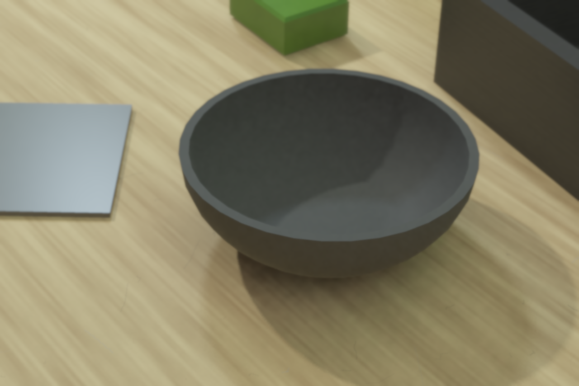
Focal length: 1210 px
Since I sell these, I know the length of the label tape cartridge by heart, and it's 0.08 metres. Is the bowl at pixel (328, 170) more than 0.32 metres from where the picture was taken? Yes
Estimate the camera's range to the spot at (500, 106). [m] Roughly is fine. 0.41 metres
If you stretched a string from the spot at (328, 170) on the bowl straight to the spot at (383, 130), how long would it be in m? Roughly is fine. 0.02 metres
